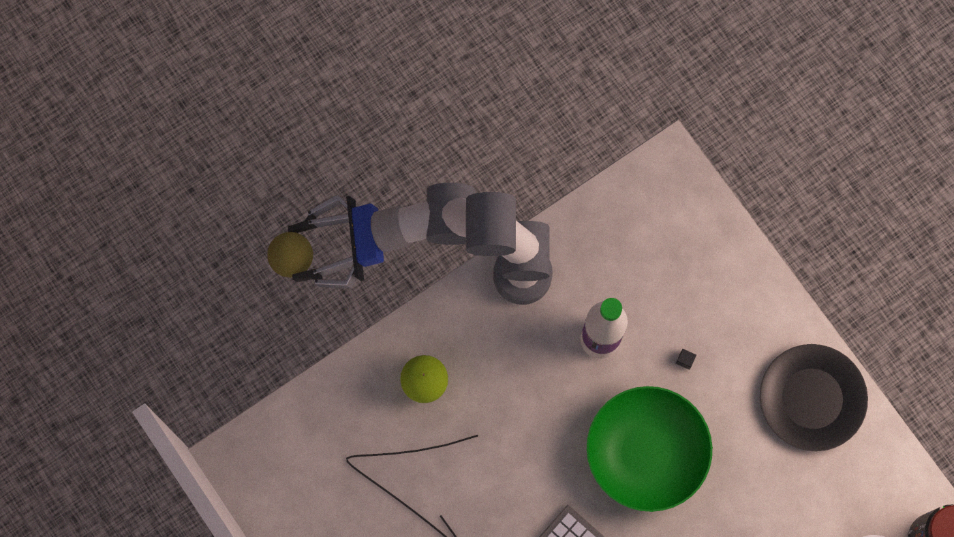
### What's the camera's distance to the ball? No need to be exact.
2.9 m.

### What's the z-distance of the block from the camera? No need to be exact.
3 m.

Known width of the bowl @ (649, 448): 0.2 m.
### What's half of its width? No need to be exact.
0.1 m.

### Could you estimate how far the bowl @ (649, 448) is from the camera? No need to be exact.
3.2 m.

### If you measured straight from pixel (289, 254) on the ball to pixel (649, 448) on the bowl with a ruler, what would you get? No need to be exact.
0.7 m.

